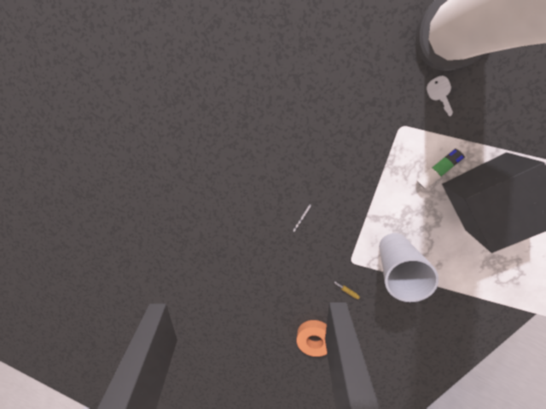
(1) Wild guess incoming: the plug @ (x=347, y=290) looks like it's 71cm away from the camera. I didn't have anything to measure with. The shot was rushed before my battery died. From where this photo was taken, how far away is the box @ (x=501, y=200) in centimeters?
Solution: 35.6cm
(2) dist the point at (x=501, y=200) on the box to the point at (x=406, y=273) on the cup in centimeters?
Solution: 15.6cm
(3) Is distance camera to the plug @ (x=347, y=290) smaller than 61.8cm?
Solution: yes
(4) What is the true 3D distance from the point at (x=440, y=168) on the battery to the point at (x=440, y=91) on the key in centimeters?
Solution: 10.3cm
